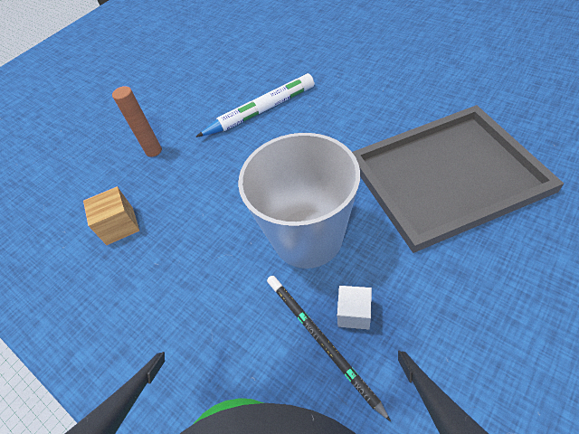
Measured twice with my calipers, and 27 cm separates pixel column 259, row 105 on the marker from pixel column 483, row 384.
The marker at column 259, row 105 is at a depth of 35.6 cm.
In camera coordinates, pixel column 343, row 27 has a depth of 43.2 cm.
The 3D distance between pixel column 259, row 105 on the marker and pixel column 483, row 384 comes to 27 cm.
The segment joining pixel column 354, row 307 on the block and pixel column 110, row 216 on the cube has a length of 17.8 cm.
